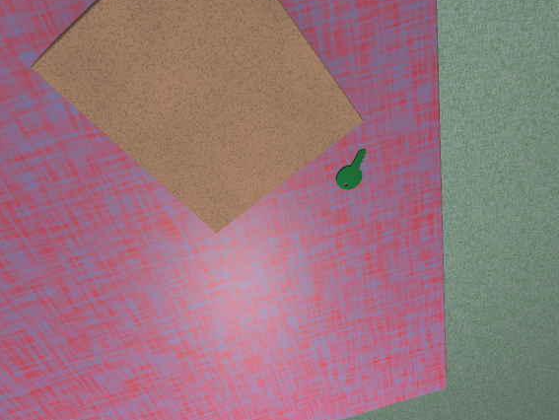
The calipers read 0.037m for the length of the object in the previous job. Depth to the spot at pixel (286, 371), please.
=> 0.6m
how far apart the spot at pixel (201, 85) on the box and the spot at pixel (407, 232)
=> 0.301m
